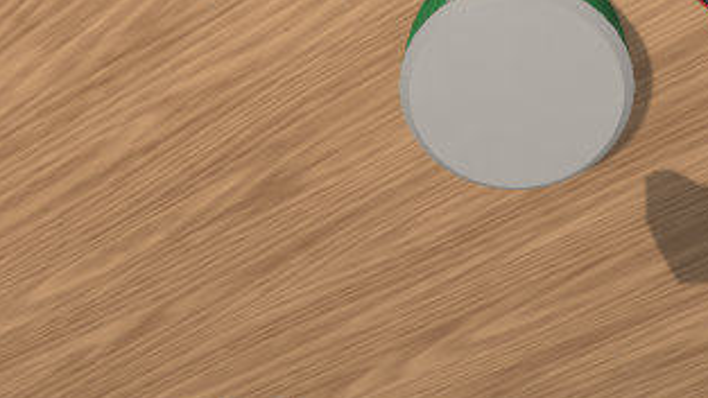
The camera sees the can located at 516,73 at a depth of 291 millimeters.
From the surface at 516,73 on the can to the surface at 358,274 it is 148 millimeters.
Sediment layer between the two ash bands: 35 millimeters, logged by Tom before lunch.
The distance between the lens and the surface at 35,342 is 462 millimeters.
